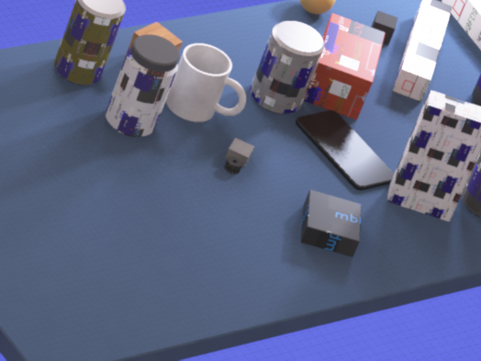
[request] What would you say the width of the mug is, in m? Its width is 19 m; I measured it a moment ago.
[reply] 19 m can't be right. It looks like about 0.1 m.
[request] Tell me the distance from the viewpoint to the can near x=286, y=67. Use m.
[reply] Estimated at 4.94 m.
